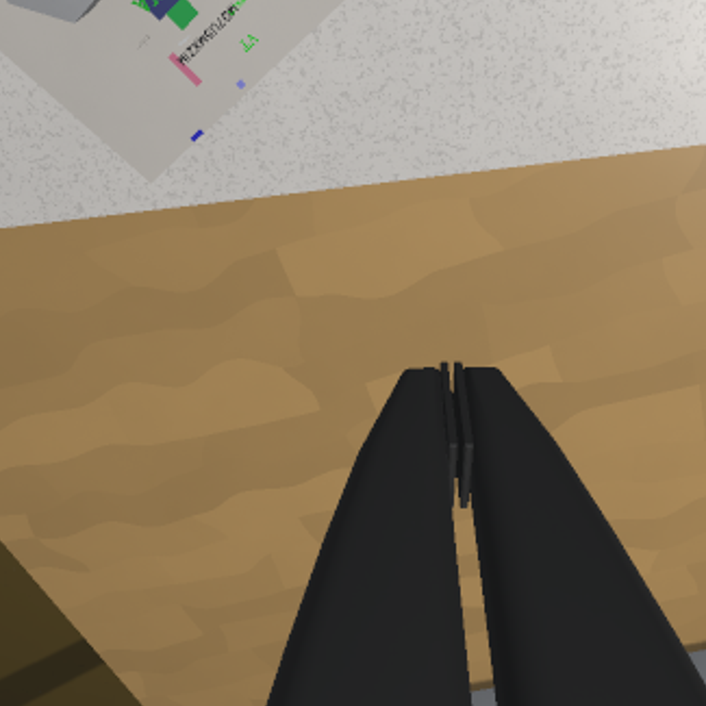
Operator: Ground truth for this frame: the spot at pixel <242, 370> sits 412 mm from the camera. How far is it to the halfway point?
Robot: That comes to 206 mm.
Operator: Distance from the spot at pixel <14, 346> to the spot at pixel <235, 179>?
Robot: 154 mm
